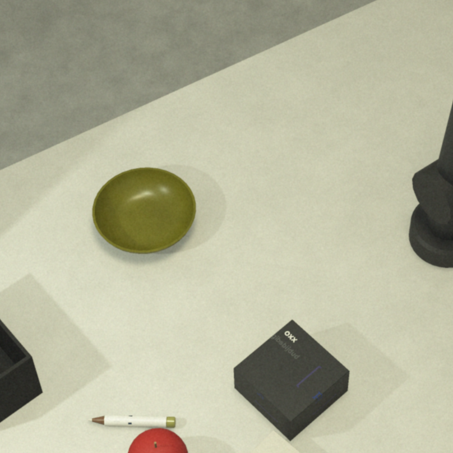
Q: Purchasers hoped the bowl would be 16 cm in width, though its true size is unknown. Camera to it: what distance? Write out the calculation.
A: Real size ~ 12.5 cm
Endpoints: (92, 210), (195, 210)
Apparent size = 195 - 92 = 103 px
Focal length ~ 1360 px
Depth = focal length * real size / apparent size = 1360 * 12.5 / 103 = 165.0 cm
